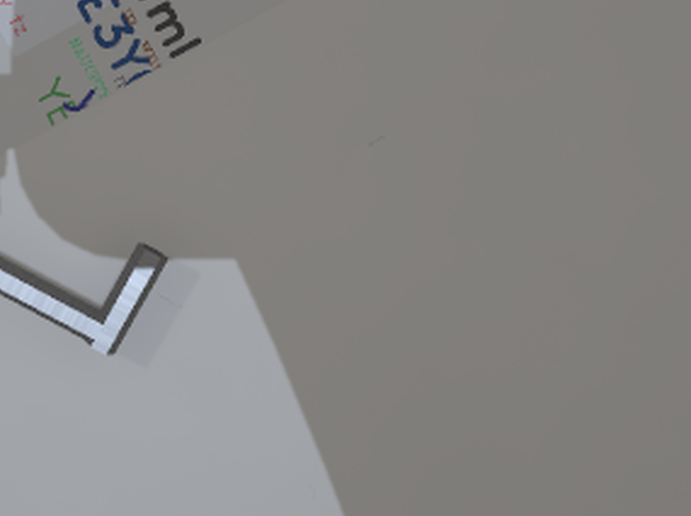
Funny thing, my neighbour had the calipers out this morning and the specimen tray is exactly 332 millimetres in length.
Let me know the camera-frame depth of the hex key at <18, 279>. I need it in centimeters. 35.8 cm
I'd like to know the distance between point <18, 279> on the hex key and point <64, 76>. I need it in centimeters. 5.7 cm
